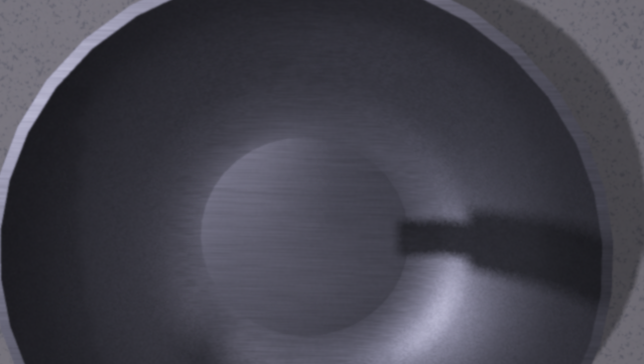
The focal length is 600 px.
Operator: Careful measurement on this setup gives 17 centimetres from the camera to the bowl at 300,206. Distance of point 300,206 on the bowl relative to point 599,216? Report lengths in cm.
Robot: 7.6
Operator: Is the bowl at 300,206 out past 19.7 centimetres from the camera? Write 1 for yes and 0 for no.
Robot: 0
